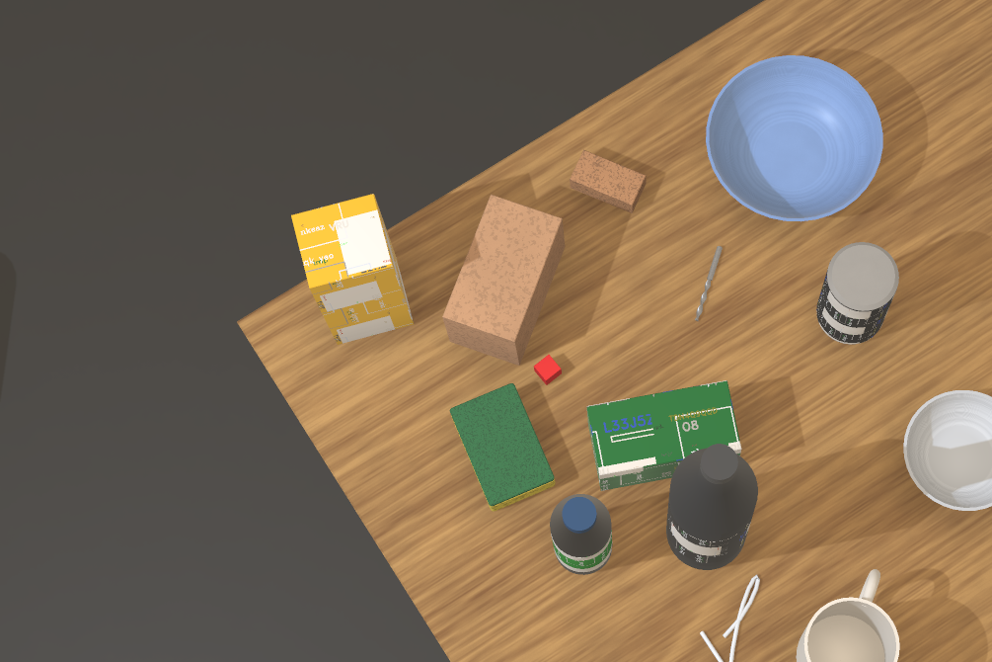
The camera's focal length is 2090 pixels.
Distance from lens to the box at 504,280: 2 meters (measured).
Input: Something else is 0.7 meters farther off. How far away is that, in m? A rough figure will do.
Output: 2.7 meters.
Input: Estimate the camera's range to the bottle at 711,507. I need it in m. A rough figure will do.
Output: ~1.8 meters.
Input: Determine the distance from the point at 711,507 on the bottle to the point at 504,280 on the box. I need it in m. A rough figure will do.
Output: ~0.3 meters.
